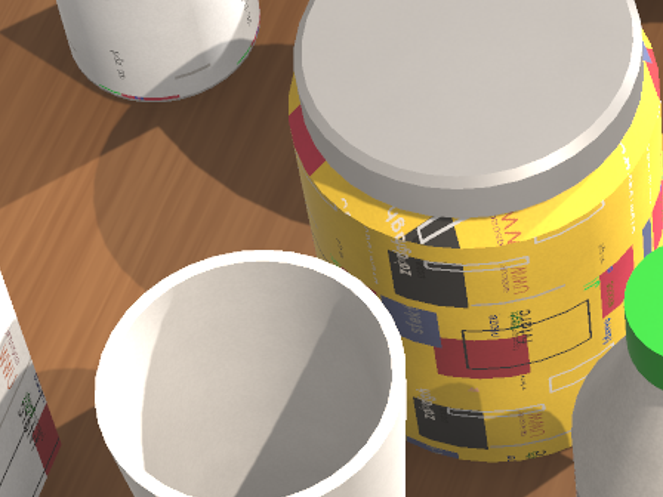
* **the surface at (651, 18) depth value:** 0.866 meters.
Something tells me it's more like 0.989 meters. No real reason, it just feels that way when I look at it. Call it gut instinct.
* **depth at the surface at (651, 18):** 0.866 meters.
